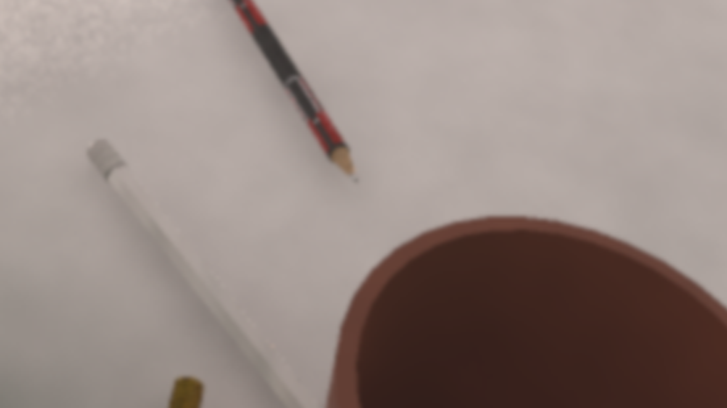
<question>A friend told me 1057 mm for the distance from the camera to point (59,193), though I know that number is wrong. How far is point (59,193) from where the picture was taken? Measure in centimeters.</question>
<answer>That's 28.9 centimeters.</answer>
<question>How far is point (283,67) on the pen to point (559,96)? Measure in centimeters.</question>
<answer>That's roughly 10.5 centimeters.</answer>
